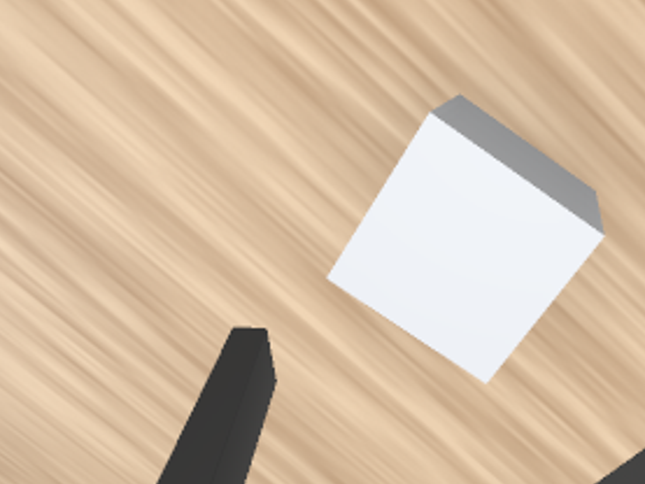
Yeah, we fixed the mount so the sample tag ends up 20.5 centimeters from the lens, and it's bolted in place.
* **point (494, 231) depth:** 12.9 centimeters
